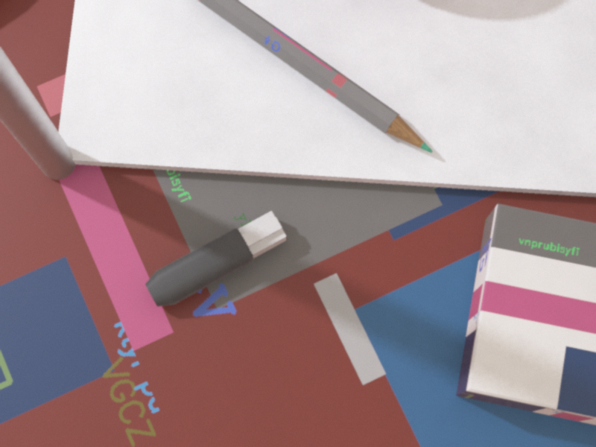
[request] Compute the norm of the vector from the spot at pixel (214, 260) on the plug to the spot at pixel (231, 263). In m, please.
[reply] 0.006 metres
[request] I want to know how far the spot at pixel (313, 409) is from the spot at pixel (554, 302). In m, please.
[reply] 0.097 metres
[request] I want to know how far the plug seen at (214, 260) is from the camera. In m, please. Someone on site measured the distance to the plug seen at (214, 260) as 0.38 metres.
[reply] 0.38 metres
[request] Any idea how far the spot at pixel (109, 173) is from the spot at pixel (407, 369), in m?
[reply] 0.139 metres
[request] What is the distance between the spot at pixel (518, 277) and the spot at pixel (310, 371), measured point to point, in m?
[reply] 0.085 metres
